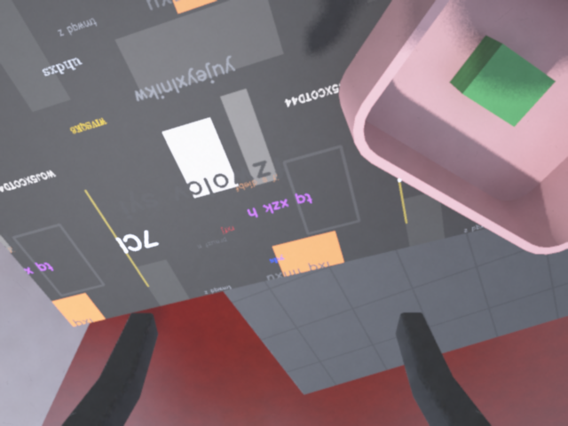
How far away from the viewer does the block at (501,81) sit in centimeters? 19.3 cm
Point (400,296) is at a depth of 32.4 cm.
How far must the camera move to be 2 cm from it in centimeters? 30.4 cm
